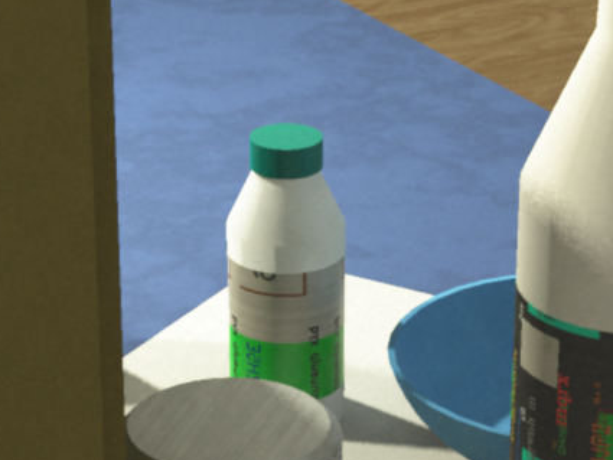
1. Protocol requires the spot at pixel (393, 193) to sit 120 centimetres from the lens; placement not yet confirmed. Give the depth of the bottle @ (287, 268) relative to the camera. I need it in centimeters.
96.1
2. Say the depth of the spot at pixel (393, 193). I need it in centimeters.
123.9
